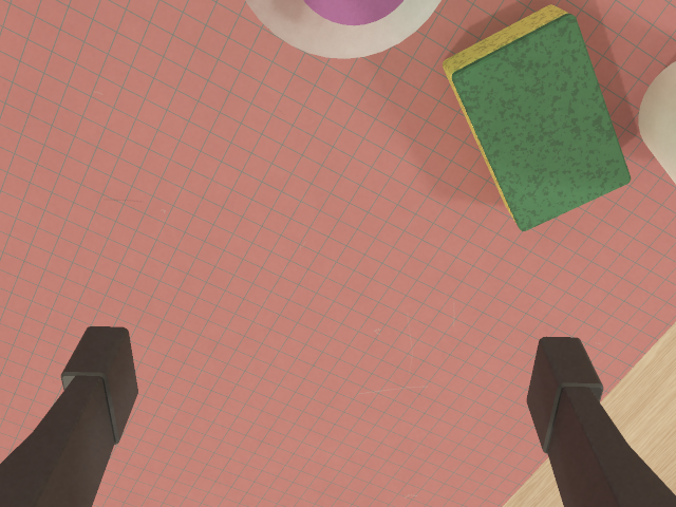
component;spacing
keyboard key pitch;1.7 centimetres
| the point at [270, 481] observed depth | 48.5 centimetres |
